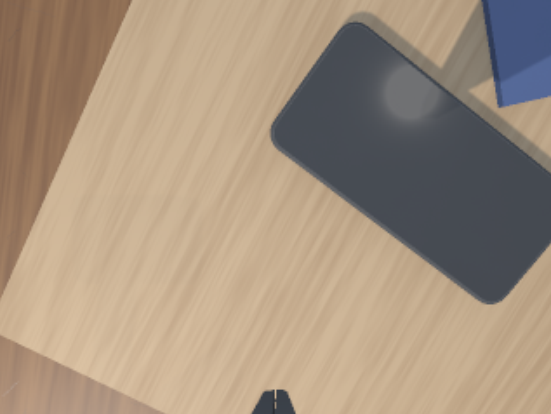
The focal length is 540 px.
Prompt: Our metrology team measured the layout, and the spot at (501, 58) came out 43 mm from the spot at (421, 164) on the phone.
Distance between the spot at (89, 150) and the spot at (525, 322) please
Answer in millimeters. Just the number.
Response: 170

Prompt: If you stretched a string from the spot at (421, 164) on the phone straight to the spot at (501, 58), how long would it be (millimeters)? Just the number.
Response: 43

